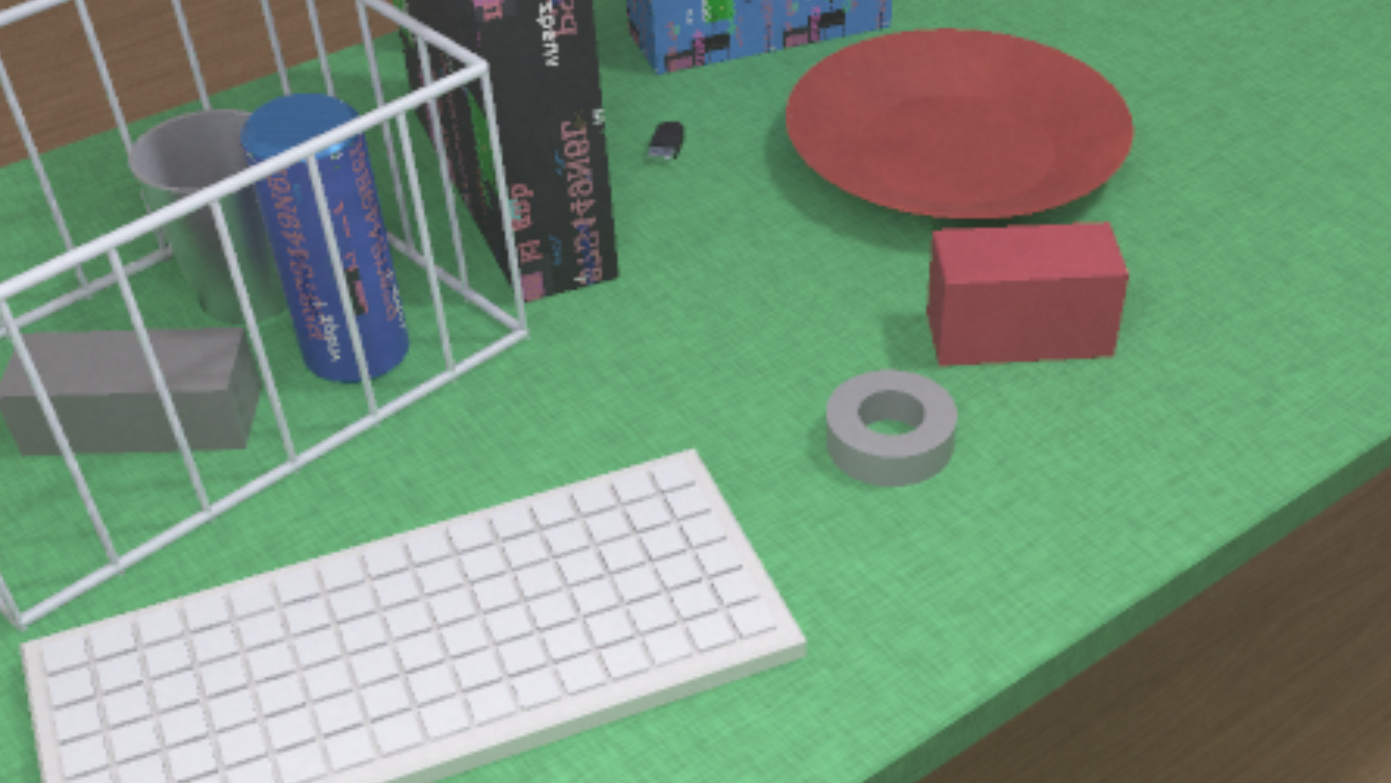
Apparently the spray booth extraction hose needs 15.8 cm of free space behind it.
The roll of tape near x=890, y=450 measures 6 cm across.
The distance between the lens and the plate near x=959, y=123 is 98.2 cm.
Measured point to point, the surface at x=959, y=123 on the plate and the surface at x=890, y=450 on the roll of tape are 30.7 cm apart.
